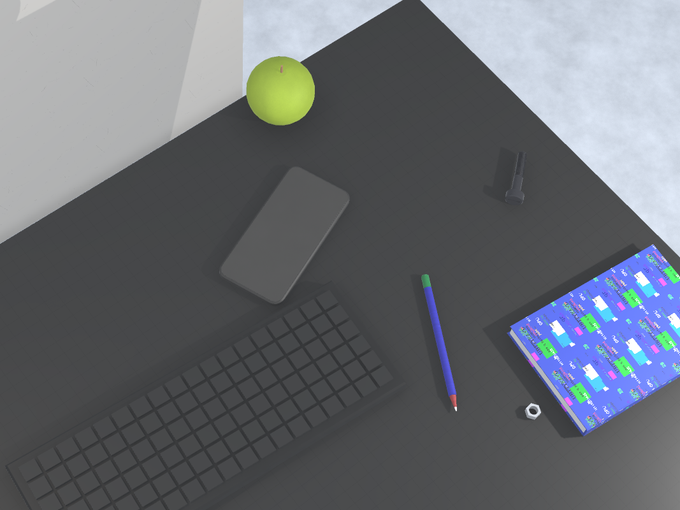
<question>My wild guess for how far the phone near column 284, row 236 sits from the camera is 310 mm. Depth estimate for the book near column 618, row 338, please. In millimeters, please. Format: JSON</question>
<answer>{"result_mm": 1233}</answer>
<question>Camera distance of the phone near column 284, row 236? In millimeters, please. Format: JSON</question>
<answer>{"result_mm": 1269}</answer>
